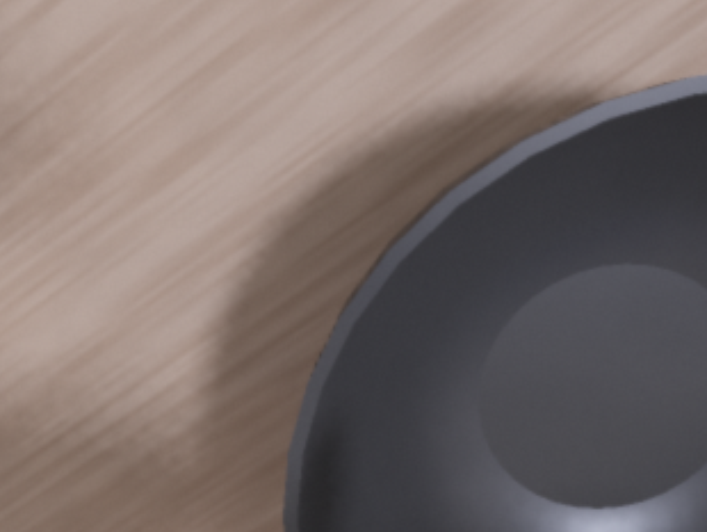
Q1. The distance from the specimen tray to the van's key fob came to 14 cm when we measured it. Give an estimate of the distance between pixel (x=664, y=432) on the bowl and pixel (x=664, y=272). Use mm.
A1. Approximately 45 millimeters.

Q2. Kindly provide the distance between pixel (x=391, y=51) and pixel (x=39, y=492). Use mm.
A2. Approximately 153 millimeters.

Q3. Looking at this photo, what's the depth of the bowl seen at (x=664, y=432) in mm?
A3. Approximately 270 millimeters.

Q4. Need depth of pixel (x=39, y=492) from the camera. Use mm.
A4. Approximately 266 millimeters.

